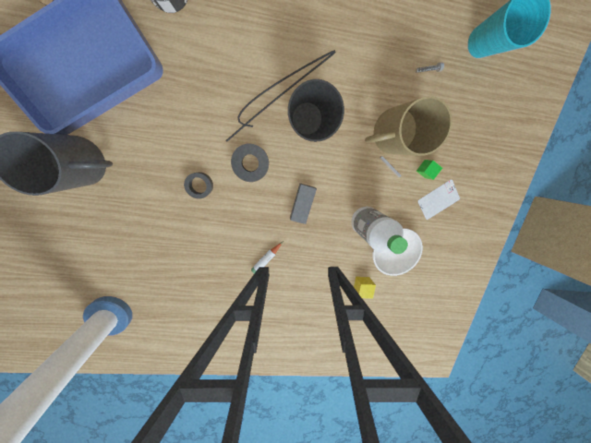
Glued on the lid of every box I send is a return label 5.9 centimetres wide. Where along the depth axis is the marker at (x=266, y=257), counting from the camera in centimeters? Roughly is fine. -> 51 centimetres
